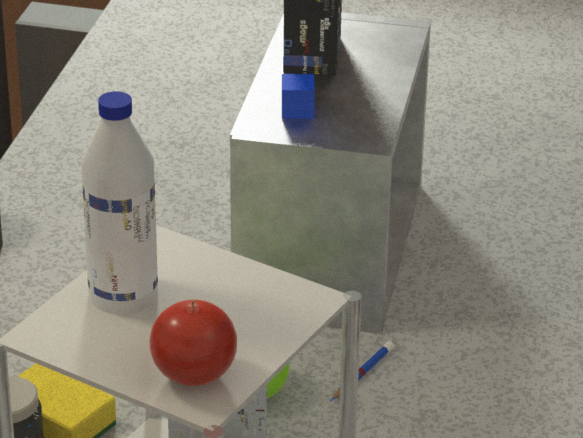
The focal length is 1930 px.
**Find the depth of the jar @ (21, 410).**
roughly 1.93 m

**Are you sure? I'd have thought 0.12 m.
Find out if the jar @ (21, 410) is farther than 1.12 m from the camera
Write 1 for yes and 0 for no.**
1

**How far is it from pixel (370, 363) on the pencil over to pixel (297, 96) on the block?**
roughly 0.31 m

